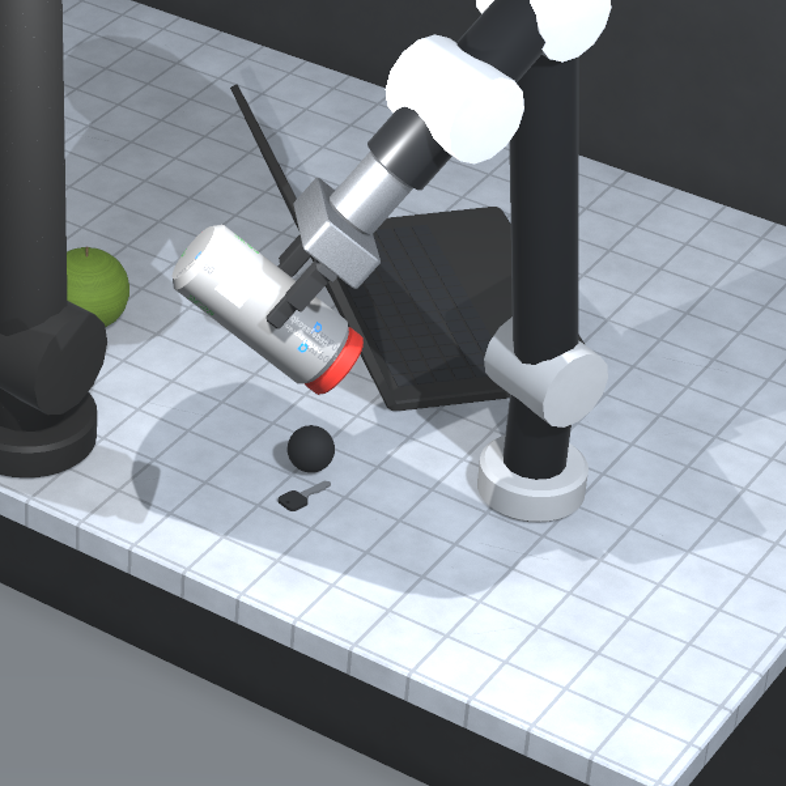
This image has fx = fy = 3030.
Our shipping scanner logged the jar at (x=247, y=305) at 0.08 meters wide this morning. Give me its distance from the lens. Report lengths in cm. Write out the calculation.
Physical size ~ 8.0 cm (from the question)
Edges: (243, 341), (291, 279)
Size in the image = sqrt((291 - 243)**2 + (341 - 279)**2) = 78 px
Distance from the camera = focal length * physical size / size in the image = 3030 * 8.0 / 78 = 310.8 cm
